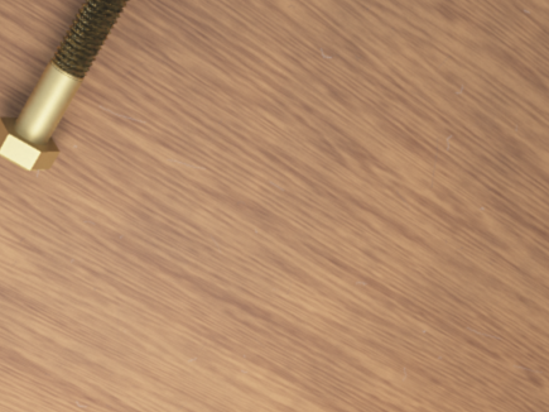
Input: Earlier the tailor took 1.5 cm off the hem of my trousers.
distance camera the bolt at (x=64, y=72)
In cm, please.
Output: approx. 37.3cm
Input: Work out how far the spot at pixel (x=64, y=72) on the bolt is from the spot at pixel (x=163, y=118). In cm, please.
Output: approx. 6.3cm
